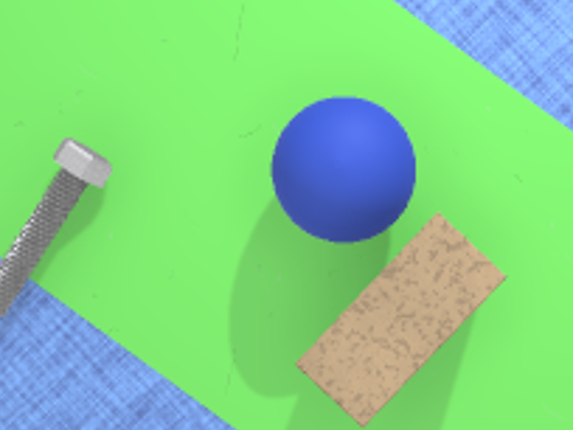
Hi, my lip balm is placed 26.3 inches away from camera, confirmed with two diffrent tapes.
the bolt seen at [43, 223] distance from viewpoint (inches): 17.6
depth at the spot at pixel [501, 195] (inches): 17.1
